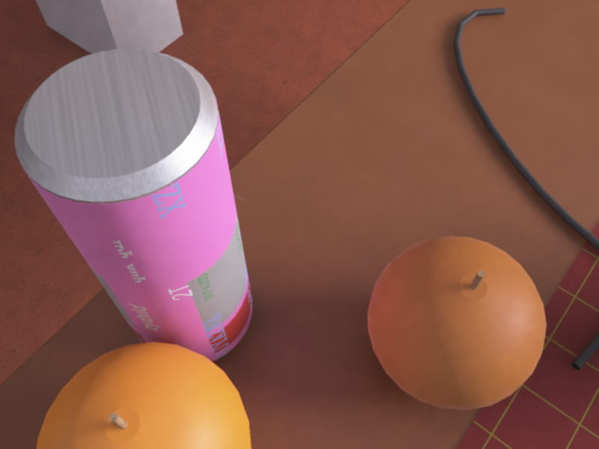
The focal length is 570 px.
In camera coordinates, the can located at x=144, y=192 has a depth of 13.8 cm.
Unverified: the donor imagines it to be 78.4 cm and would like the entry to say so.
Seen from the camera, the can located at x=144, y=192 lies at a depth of 13.8 cm.
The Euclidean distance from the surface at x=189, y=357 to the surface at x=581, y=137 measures 24.7 cm.
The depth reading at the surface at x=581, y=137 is 31.6 cm.
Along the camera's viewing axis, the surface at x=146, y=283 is 17.5 cm out.
